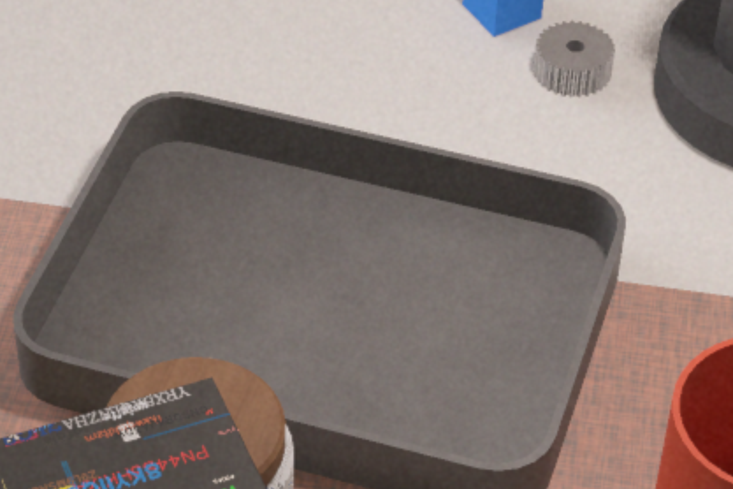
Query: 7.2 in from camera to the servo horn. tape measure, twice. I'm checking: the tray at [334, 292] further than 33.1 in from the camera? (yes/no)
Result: yes
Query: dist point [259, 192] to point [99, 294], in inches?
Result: 4.2
